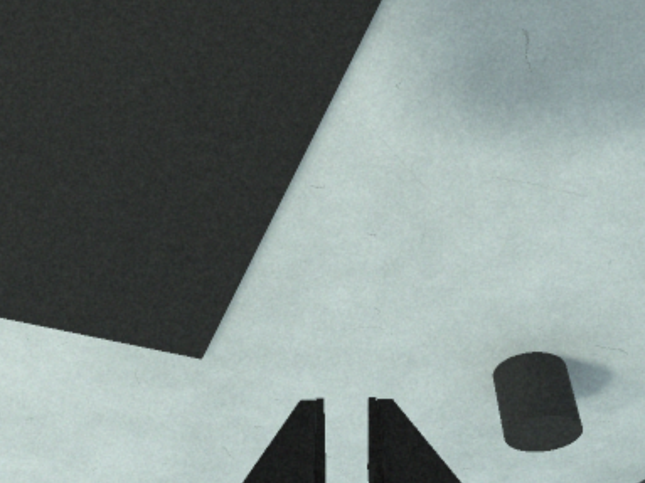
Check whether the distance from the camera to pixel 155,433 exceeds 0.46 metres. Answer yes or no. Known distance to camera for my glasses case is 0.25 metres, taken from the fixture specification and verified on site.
no
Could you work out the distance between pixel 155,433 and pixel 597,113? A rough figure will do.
About 0.23 metres, straight-line.
